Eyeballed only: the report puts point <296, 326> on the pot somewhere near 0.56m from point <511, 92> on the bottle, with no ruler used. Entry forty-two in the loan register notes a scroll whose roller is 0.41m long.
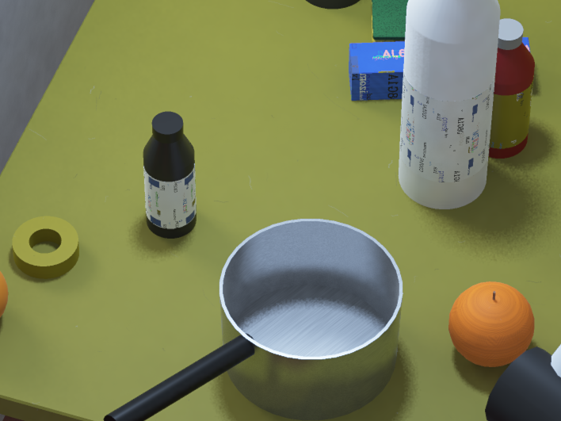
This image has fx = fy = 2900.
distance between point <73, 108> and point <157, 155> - 0.22m
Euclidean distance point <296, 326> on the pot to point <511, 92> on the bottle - 0.32m
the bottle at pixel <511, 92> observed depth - 2.86m
